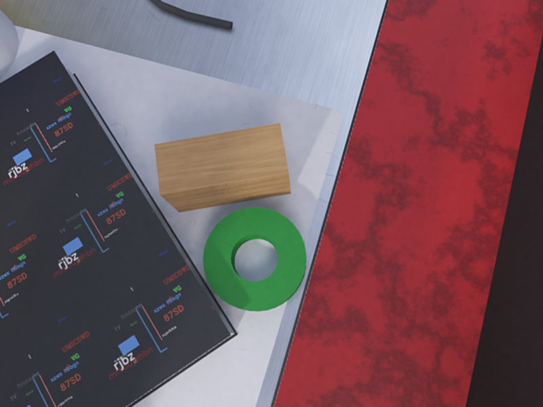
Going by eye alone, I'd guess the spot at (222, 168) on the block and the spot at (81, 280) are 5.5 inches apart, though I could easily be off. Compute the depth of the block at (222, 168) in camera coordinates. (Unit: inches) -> About 13 inches.
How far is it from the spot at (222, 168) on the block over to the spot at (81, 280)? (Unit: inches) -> Around 4.6 inches.
